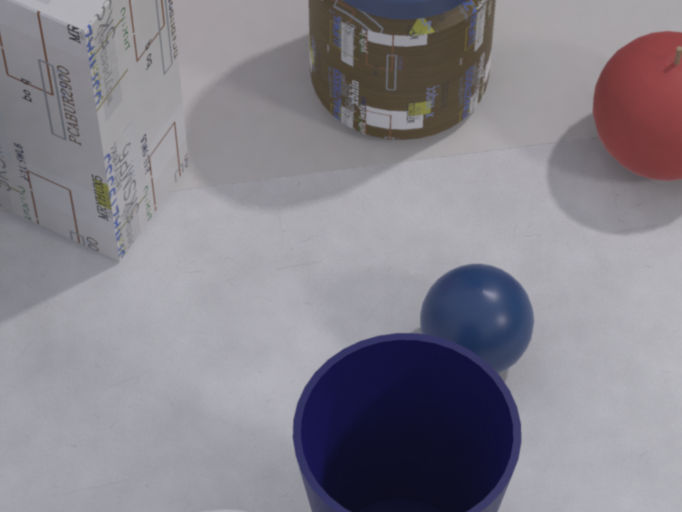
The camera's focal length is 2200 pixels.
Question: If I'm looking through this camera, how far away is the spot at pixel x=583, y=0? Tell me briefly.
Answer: Around 107.3 cm.

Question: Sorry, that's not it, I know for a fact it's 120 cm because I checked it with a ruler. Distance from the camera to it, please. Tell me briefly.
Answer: Depth: 120 cm.

